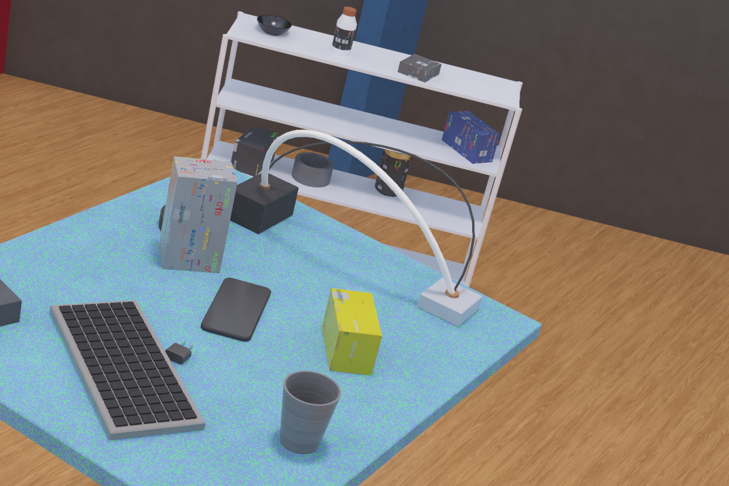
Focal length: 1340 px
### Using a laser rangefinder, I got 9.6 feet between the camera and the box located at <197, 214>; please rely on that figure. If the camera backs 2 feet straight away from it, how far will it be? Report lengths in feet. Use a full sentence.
Going by the figure you gave, it's 11.6 feet.

